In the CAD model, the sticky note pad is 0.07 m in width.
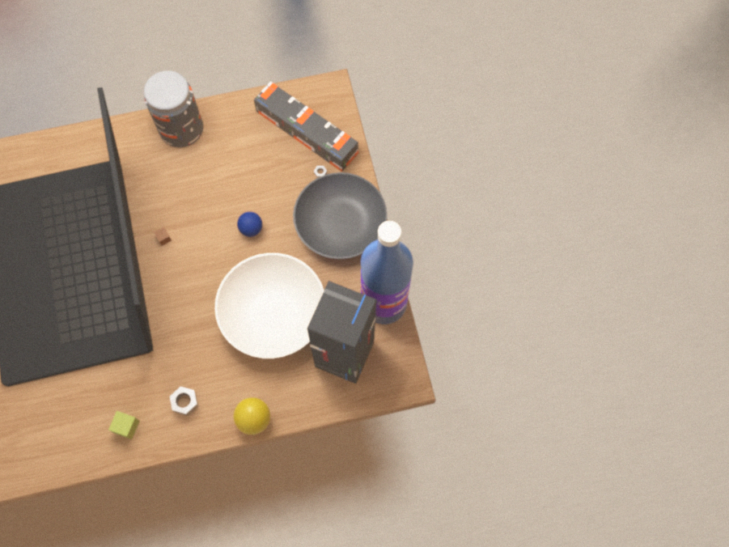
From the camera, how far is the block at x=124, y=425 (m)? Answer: Approximately 1.32 m
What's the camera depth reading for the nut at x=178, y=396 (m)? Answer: Approximately 1.35 m
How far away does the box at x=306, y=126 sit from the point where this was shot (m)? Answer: Approximately 1.49 m
